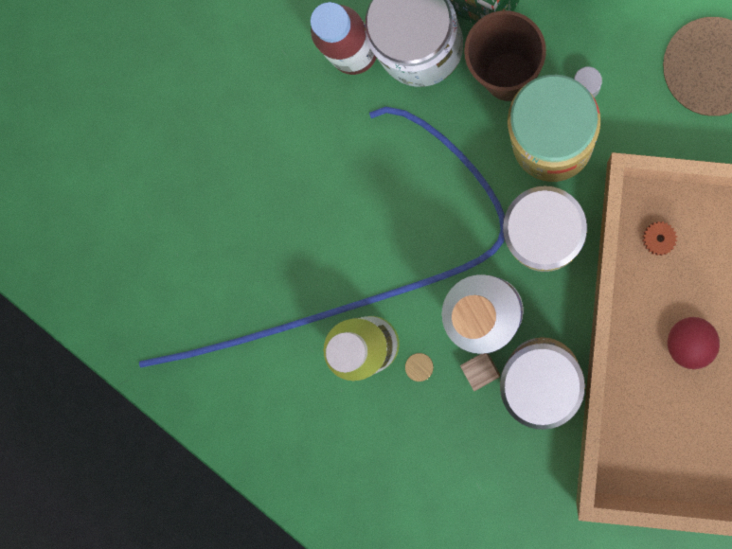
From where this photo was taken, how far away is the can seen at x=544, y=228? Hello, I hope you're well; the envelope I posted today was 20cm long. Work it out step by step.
True span ≈ 6.5 cm
Opposite edges: (515, 199), (574, 257)
Span in the image = √((574 - 515)² + (257 - 199)²) = 83 px
Focal length ≈ 1160 px
Distance from the camera = focal length × true span / span in the image = 1160 × 6.5 / 83 = 90.8 cm
